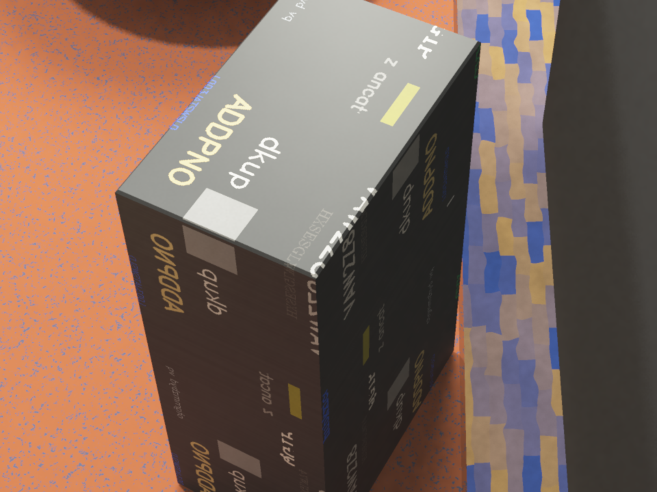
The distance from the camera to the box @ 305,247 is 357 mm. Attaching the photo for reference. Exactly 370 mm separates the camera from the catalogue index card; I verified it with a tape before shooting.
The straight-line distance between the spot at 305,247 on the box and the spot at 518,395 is 1115 mm.
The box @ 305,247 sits 357 mm from the camera.
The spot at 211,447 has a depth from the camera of 458 mm.
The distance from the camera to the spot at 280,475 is 447 mm.
